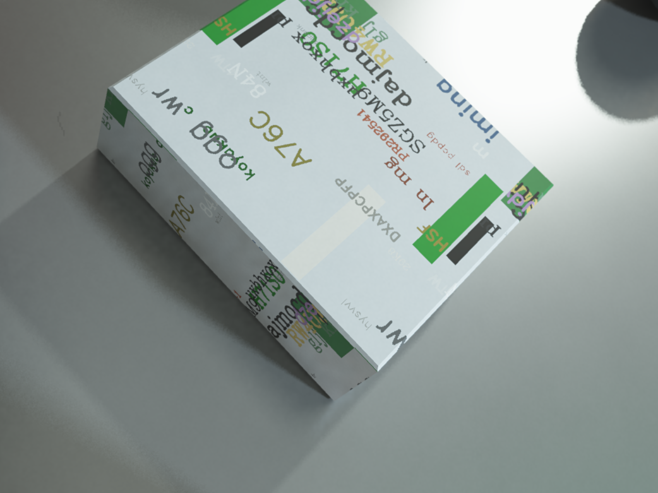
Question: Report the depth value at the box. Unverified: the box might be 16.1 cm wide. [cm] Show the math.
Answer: Actual size ≈ 8.7 cm
Edges: (188, 37), (448, 297)
Apparent size = √((448 − 188)² + (297 − 37)²) = 368 px
Focal length ≈ 850 px
Depth = focal length × actual size ÷ apparent size = 850 × 8.7 ÷ 368 = 20.1 cm
